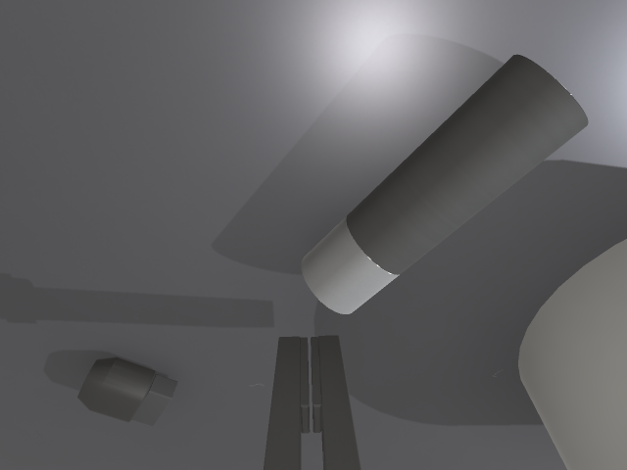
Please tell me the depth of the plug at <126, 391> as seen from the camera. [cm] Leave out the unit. 13.5
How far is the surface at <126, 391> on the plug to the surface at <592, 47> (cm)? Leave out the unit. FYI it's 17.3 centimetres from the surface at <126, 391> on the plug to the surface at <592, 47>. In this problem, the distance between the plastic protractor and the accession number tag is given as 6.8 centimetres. 17.3
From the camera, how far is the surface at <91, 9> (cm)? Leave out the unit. 8.2
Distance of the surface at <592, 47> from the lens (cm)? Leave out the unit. 8.5
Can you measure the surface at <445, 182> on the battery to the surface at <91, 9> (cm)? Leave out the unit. 8.6
